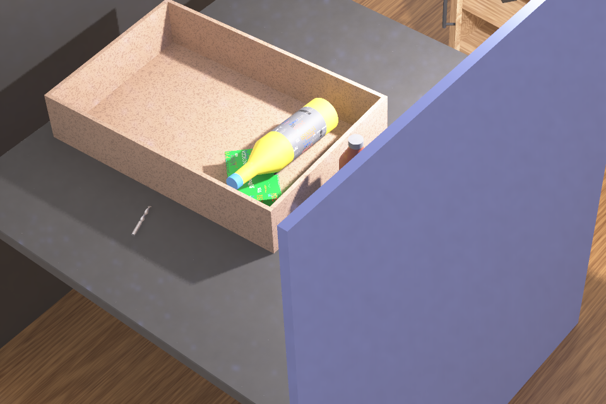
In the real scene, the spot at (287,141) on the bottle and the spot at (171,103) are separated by 37 centimetres, point to point.
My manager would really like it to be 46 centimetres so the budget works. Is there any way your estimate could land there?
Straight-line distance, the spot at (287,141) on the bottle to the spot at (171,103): 37 centimetres.
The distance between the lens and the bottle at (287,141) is 273 centimetres.
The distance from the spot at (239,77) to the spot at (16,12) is 51 centimetres.
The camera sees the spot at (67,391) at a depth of 331 centimetres.
